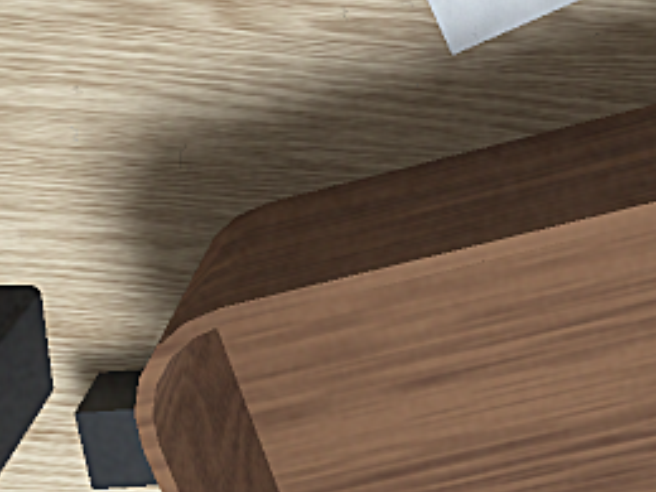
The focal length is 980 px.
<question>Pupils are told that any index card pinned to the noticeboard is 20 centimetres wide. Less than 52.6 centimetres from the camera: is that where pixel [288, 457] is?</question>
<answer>Yes.</answer>
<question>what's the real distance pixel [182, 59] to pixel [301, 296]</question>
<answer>~10.3 centimetres.</answer>
